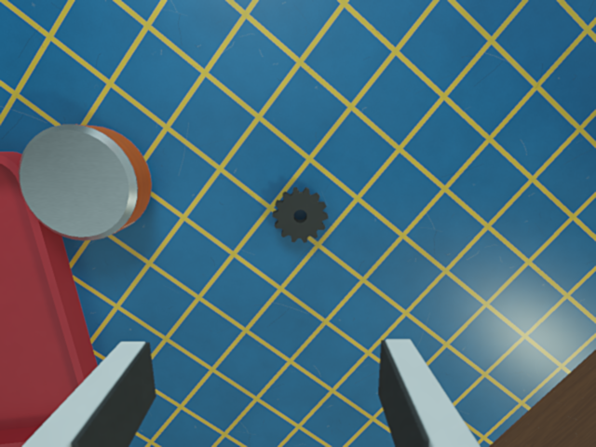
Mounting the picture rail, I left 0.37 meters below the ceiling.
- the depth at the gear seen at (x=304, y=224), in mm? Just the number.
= 281
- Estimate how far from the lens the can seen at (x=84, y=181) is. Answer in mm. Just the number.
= 247
